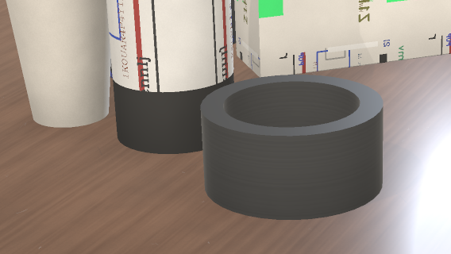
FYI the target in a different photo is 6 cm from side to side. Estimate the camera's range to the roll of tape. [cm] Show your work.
Actual size ≈ 9.8 cm
Edges: (202, 147), (382, 147)
Apparent size = 382 − 202 = 180 px
Focal length ≈ 1240 px
Distance from the camera = focal length × actual size / apparent size = 1240 × 9.8 / 180 = 67.5 cm
